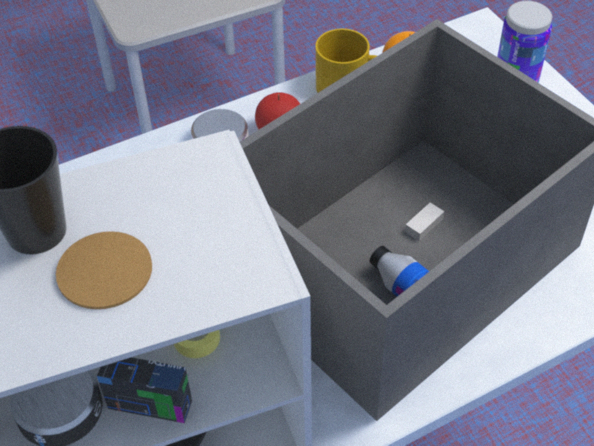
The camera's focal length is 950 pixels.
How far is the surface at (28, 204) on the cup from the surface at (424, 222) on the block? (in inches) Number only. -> 25.4
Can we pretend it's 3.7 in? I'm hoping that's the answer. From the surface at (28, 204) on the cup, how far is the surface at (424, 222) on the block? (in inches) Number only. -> 25.4
